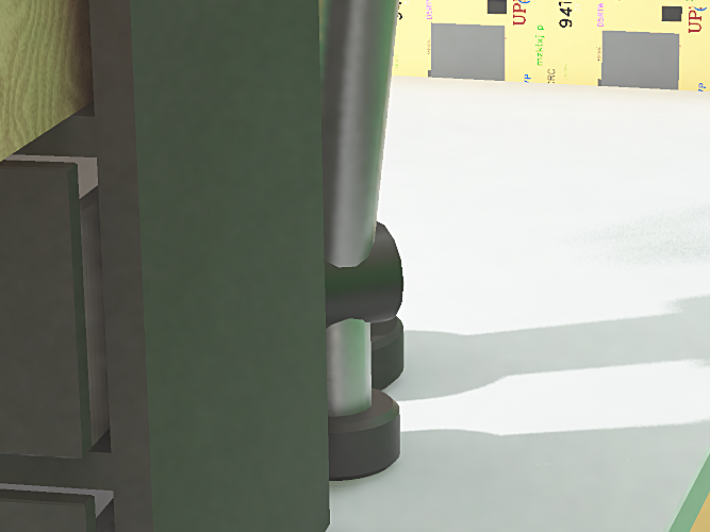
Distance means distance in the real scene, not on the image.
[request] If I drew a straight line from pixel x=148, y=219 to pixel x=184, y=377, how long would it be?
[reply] 90 mm
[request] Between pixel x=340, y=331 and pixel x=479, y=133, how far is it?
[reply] 883 mm
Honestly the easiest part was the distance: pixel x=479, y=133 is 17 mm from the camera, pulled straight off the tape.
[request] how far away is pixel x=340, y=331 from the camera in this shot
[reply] 1337 mm
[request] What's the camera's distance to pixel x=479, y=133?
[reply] It looks closer to 2196 mm, so I'd double-check that 17 mm.
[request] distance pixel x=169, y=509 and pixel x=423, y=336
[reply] 637 mm
